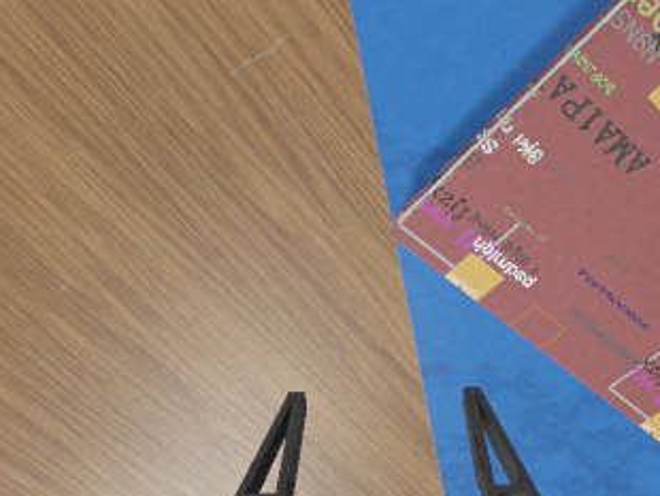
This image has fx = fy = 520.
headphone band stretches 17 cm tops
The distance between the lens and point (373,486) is 24.9 cm.
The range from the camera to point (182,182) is 17.7 cm.
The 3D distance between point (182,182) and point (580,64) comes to 12.8 cm.
